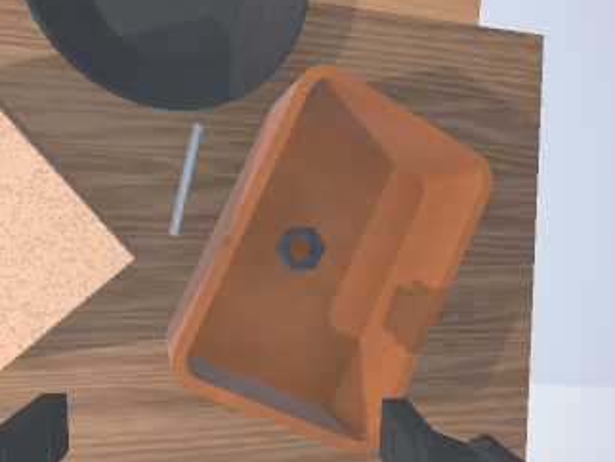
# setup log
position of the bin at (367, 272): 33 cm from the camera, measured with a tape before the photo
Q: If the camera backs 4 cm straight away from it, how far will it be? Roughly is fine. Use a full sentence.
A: Going by the figure you gave, it's 37 cm.
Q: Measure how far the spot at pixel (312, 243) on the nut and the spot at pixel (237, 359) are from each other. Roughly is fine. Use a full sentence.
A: A string stretched from the spot at pixel (312, 243) on the nut to the spot at pixel (237, 359) would measure 9 cm.
